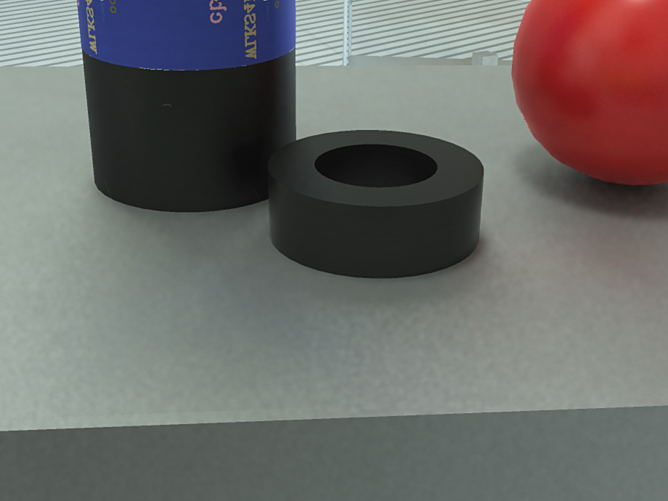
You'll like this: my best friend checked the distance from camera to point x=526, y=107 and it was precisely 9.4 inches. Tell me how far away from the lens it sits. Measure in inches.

The distance between the lens and point x=526, y=107 is 9.4 inches.

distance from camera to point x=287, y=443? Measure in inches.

The distance from the camera to point x=287, y=443 is 6.3 inches.

